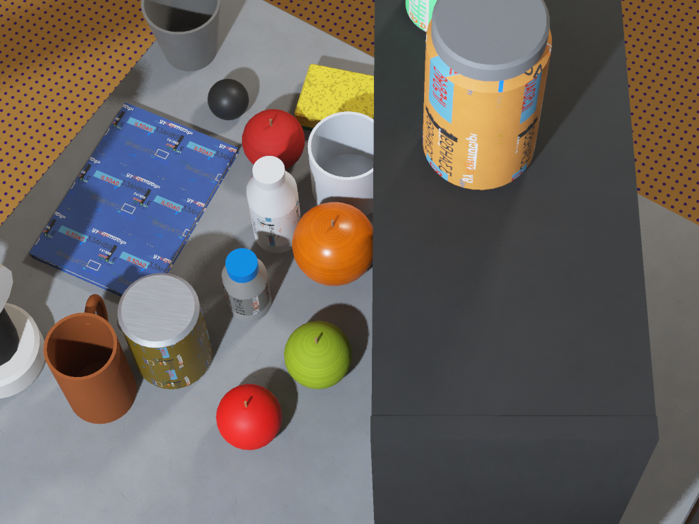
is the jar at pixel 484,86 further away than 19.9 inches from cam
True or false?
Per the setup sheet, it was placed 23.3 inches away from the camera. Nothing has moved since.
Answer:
True
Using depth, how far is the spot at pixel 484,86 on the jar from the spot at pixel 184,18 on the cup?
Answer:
About 24.4 inches
